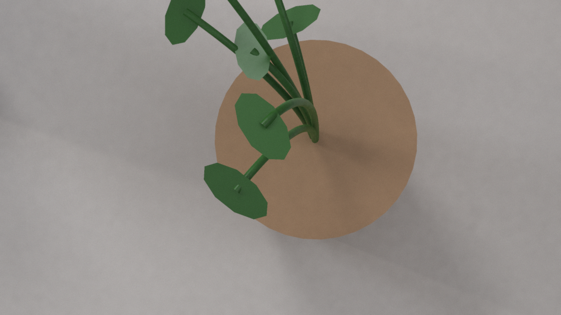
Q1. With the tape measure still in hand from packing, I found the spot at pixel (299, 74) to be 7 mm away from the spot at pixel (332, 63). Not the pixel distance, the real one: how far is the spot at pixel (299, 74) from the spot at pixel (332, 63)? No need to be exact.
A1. That 7 mm doesn't fit this picture. I'd estimate 7 cm.

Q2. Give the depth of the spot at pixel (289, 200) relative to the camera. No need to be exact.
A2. The depth is 85 cm.

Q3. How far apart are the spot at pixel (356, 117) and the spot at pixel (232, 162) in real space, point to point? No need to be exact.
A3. Approximately 8 cm.

